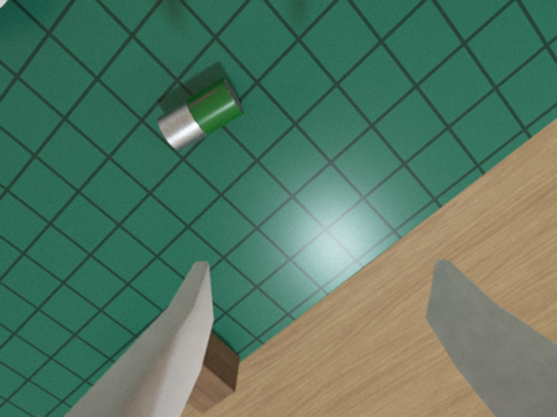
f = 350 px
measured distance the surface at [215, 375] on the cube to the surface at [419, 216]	20.2 cm
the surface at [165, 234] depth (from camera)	27.6 cm
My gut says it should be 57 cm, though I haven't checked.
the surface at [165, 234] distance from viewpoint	27.6 cm
